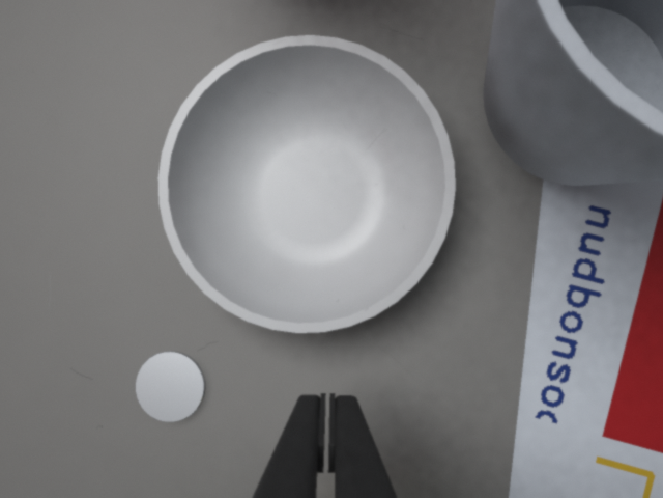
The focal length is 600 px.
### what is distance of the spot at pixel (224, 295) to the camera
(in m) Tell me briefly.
About 0.183 meters from the camera.

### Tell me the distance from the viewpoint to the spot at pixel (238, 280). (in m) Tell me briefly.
Looks like 0.193 meters.

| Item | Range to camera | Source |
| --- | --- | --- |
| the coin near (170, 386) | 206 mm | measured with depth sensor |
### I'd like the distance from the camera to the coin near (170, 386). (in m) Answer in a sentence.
I'll go with the given 0.206 meters.

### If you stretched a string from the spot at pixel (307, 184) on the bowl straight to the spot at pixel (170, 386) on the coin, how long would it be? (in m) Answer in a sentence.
I get 0.083 meters.

